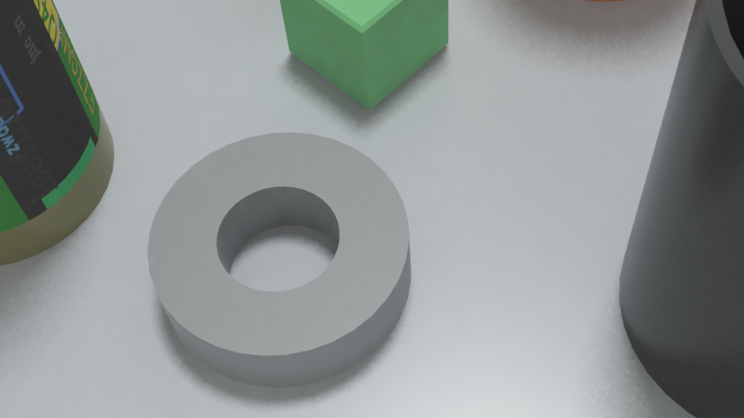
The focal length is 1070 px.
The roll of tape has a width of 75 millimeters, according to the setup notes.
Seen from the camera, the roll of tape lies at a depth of 323 millimeters.
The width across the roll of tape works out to 75 millimeters.
